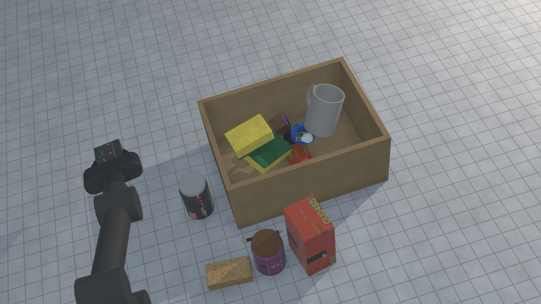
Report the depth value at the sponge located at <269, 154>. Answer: 1.51m
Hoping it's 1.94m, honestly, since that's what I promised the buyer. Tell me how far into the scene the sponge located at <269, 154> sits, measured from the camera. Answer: 1.51m
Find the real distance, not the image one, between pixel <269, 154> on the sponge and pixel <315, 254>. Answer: 0.3m
